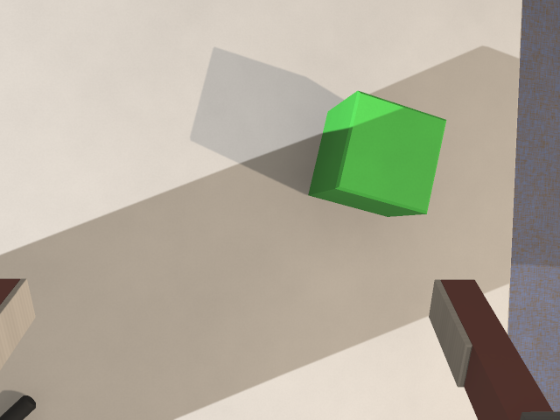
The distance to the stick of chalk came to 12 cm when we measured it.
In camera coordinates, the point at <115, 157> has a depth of 26.7 cm.
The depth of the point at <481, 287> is 31 cm.
